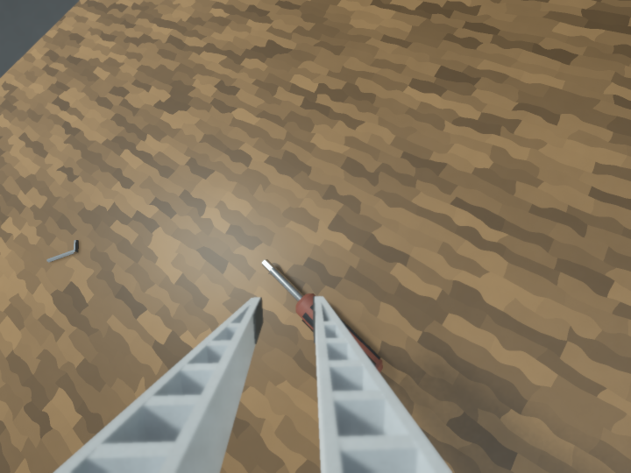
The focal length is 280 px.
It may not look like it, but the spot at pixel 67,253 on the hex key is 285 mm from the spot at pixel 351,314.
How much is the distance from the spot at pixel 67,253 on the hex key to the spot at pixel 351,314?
285 mm.
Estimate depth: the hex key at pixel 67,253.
About 275 mm.
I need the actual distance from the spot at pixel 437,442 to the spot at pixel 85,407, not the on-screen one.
About 268 mm.
